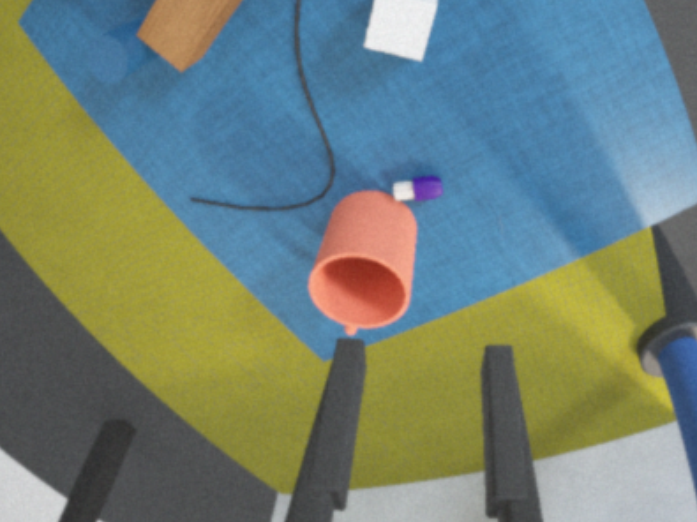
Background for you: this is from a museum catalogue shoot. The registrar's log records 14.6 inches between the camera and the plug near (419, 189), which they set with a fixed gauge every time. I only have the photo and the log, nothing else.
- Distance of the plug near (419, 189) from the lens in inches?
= 14.6
